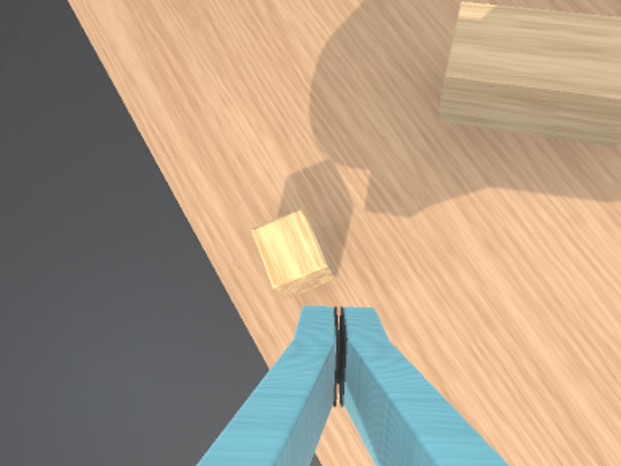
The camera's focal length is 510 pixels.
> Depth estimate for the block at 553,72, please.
I'd say 19.5 cm.
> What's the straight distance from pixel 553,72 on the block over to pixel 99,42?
23.3 cm
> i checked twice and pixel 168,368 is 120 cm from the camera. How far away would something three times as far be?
Going by the figure you gave, it's 360 cm.
